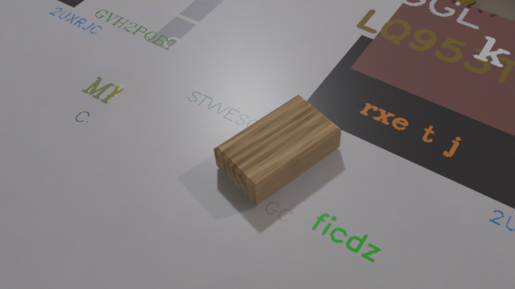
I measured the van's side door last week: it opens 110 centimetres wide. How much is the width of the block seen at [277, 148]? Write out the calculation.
Depth ≈ 27.0 cm
Endpoints: (259, 120), (298, 175)
Size in the image = √((298 − 259)² + (175 − 120)²) = 67 px
Focal length ≈ 560 px
True size = depth × size in the image ÷ focal length = 27.0 × 67 ÷ 560 = 3.2 cm
